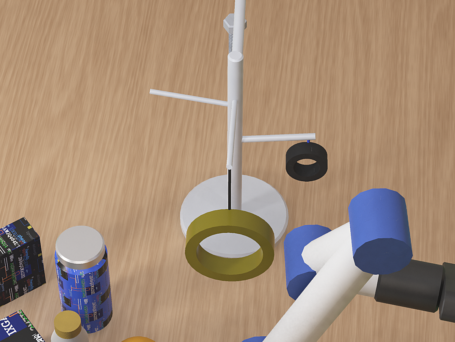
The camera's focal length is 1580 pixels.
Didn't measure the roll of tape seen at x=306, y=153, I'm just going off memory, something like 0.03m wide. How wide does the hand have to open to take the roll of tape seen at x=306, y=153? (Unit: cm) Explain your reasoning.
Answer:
Depth ~ 187.9 cm
Edge pixels: (286, 161), (327, 161)
Size in pixels = 327 - 286 = 41 px
Actual size = depth * size in pixels / focal length = 187.9 * 41 / 1580 = 4.9 cm
